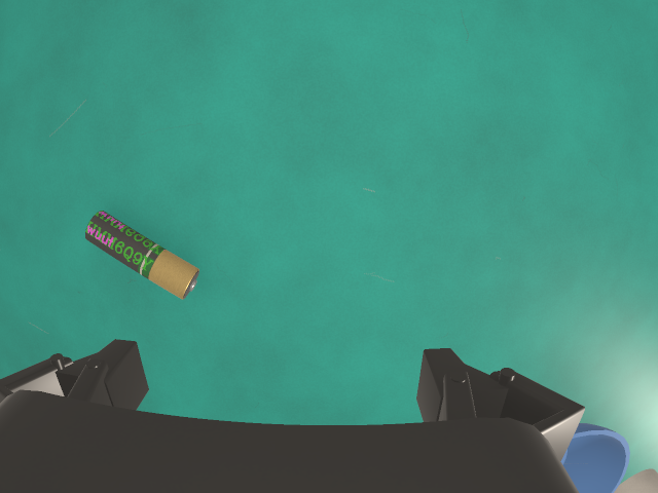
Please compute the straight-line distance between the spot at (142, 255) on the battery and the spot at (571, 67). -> They're about 19.4 cm apart.
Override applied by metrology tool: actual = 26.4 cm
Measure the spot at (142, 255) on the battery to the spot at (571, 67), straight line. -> No need to estimate: it's 26.4 cm.
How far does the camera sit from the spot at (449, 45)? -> 17.8 cm.
